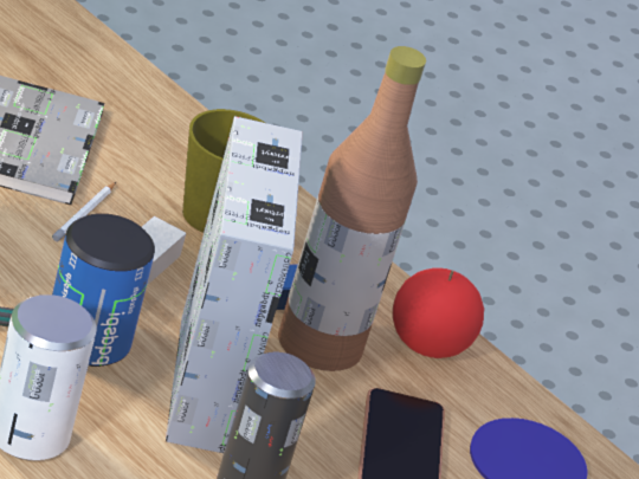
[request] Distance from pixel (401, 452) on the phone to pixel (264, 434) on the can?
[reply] Measured in 3D, the distance from pixel (264, 434) on the can to pixel (401, 452) on the phone is 19 centimetres.
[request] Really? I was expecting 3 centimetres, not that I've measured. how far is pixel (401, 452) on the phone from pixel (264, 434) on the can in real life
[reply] Between pixel (264, 434) on the can and pixel (401, 452) on the phone, the distance is 19 centimetres.
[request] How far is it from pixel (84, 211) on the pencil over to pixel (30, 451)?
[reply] A string stretched from pixel (84, 211) on the pencil to pixel (30, 451) would measure 34 centimetres.
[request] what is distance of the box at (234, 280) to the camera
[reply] The camera sees the box at (234, 280) at a depth of 198 centimetres.
